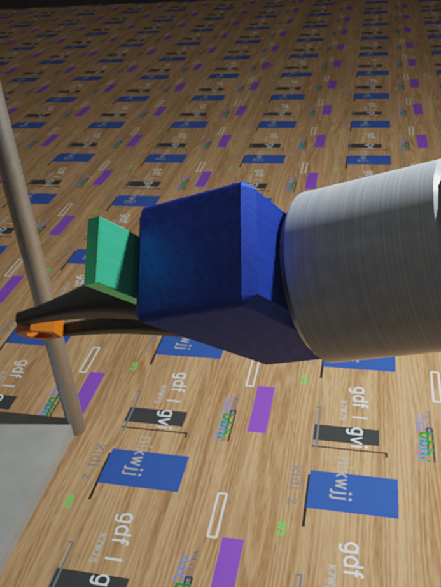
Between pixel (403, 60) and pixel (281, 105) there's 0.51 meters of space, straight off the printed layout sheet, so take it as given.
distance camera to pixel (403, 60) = 1.945 meters.
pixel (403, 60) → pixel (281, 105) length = 0.51 meters.
